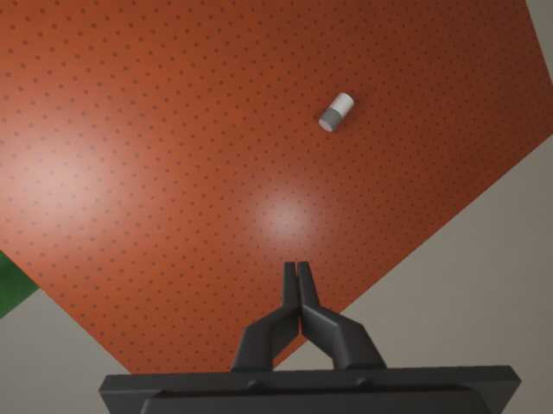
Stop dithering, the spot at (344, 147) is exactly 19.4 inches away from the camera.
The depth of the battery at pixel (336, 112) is 17.7 inches.
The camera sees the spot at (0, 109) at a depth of 14.2 inches.
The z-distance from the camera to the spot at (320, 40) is 18 inches.
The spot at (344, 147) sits 19.4 inches from the camera.
